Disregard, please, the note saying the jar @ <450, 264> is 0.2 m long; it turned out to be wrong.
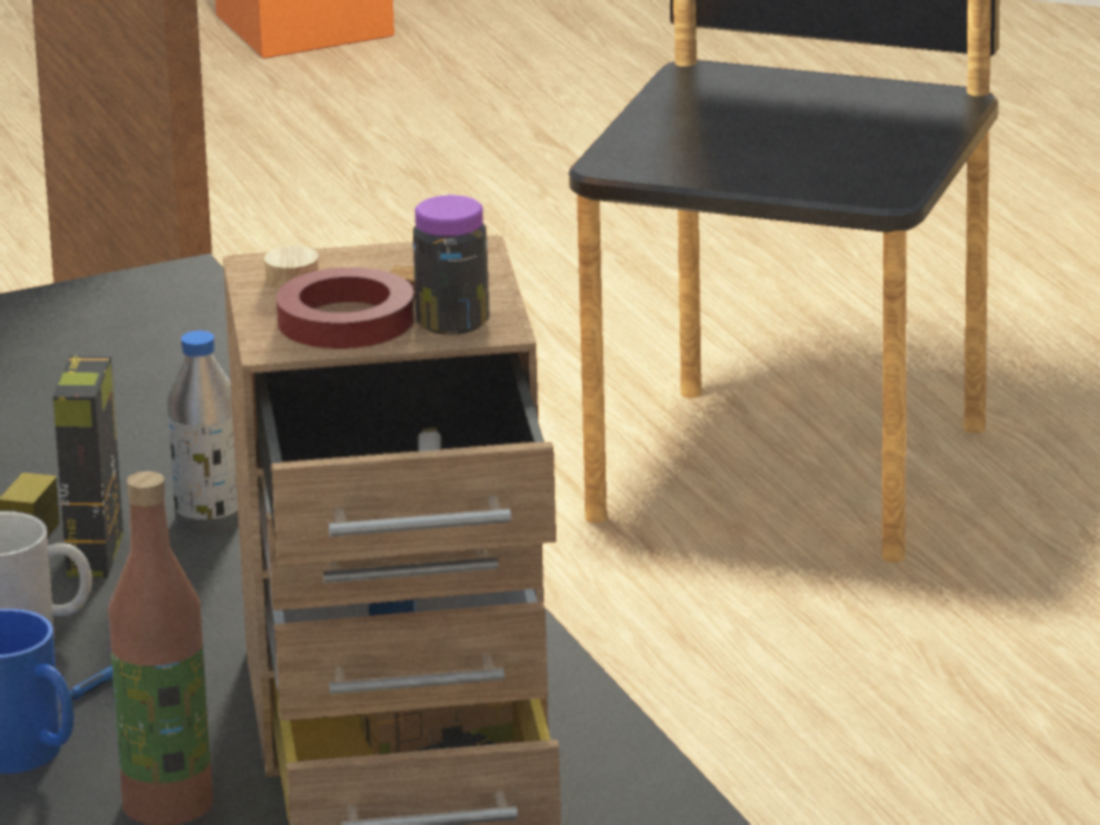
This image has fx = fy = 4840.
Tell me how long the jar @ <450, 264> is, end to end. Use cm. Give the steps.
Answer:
Distance from the camera ≈ 396.8 cm
Edge pixels: (448, 195), (453, 334)
Apparent span = √((453 − 448)² + (334 − 195)²) = 139 px
Real span = distance from the camera × apparent span ÷ focal length = 396.8 × 139 ÷ 4840 = 11.4 cm
